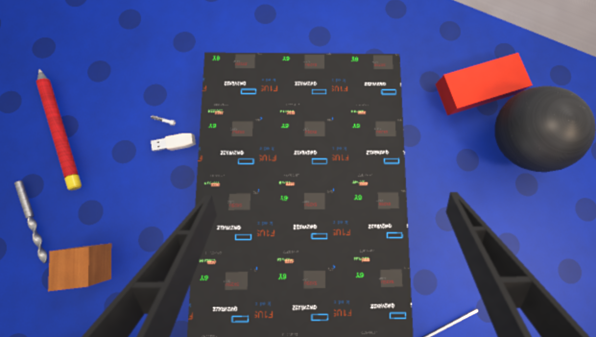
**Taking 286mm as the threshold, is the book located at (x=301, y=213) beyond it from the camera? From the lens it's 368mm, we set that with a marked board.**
yes

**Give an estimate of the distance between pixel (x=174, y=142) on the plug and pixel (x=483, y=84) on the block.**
361mm

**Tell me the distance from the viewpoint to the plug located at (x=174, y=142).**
401mm

